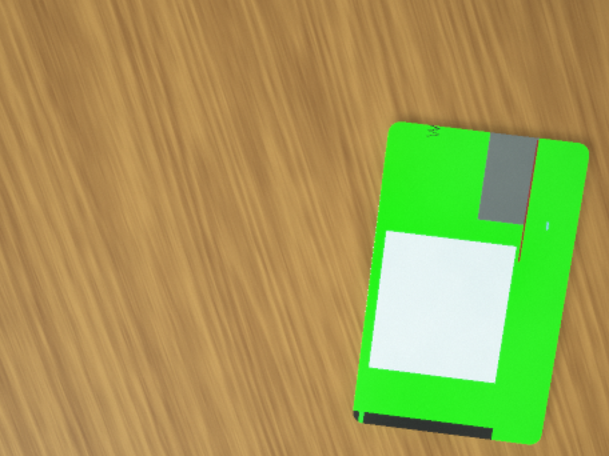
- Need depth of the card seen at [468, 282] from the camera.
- 155 mm.
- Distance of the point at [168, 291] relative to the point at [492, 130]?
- 100 mm.
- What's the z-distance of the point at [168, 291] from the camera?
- 166 mm.
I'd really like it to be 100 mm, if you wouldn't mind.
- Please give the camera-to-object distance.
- 166 mm.
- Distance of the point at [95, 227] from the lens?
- 166 mm.
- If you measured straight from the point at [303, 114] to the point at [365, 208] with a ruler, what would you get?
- 31 mm.
